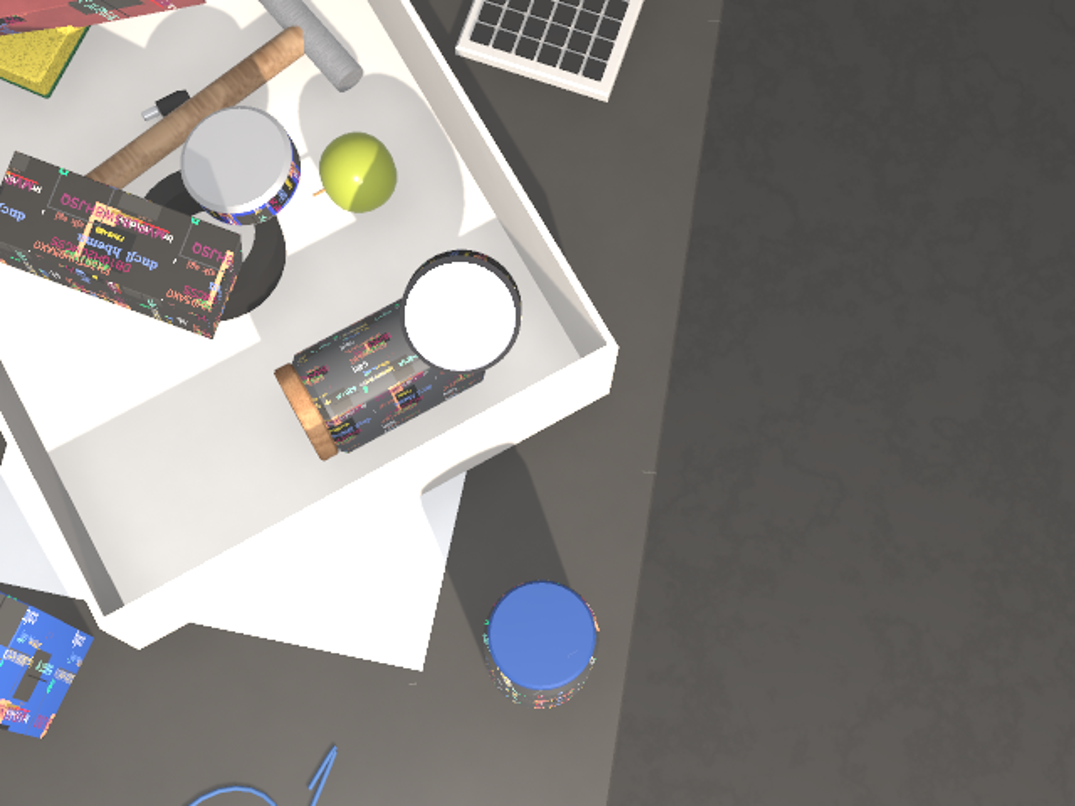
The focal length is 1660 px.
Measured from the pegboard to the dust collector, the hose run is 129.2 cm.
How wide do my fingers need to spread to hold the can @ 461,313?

8.4 cm

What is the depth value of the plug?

131.7 cm

